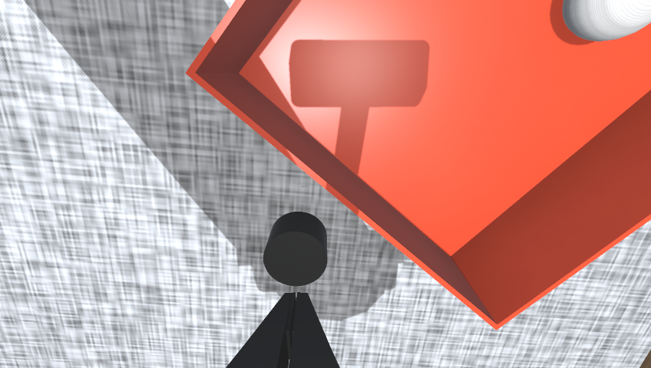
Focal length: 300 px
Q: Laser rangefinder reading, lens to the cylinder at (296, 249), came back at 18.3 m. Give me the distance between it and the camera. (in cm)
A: Roughly 18.3cm. The 18.3 m figure must have the wrong number or unit.
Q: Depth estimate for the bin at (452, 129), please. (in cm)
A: 18.4cm
